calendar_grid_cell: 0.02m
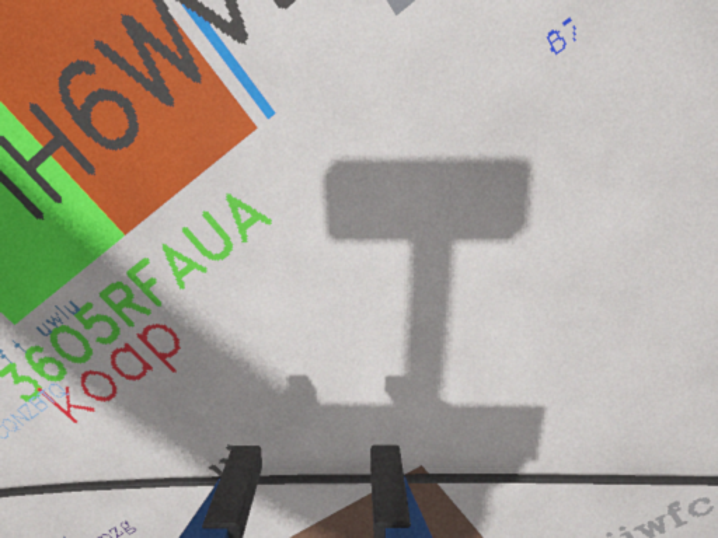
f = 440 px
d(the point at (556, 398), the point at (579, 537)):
0.08m.
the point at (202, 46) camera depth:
0.13m.
